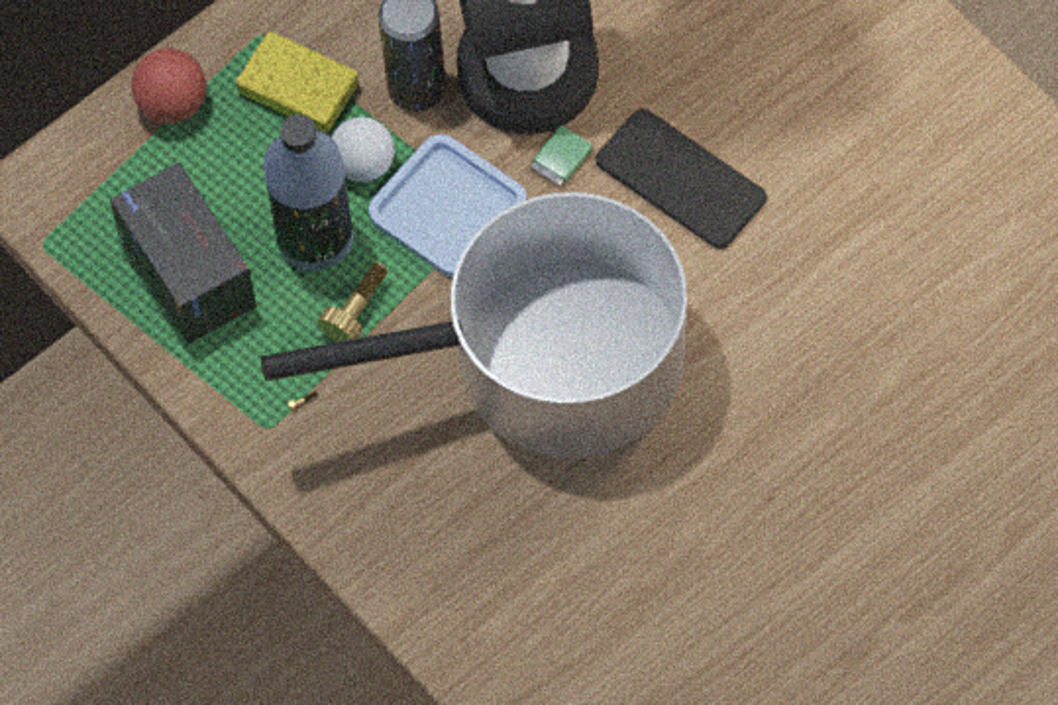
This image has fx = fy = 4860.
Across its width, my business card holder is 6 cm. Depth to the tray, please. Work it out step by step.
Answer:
Actual size ≈ 10.9 cm
Edge pixels: (404, 248), (483, 160)
Apparent size = sqrt((483 - 404)^2 + (248 - 160)^2) = 118 px
Distance = focal length * actual size / apparent size = 4860 * 10.9 / 118 = 448.9 cm
